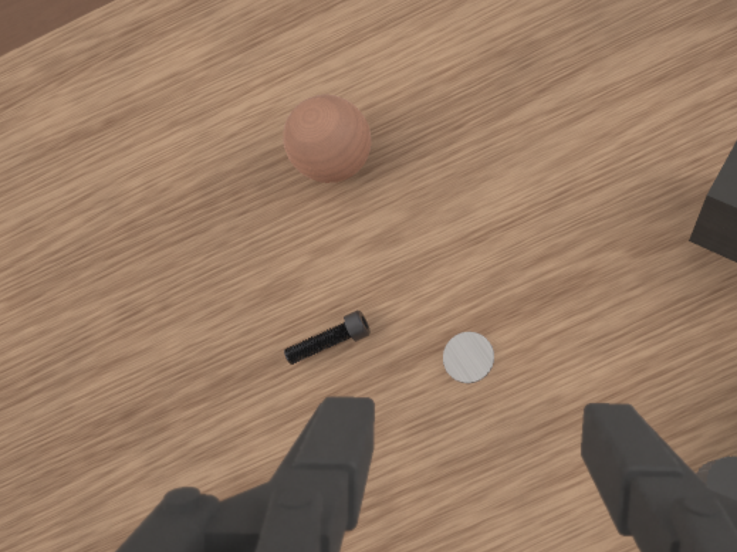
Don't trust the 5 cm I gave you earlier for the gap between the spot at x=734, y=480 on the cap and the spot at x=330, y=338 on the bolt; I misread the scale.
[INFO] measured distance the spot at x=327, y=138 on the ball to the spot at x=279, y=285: 7 cm.
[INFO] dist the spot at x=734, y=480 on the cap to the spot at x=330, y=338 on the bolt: 16 cm.
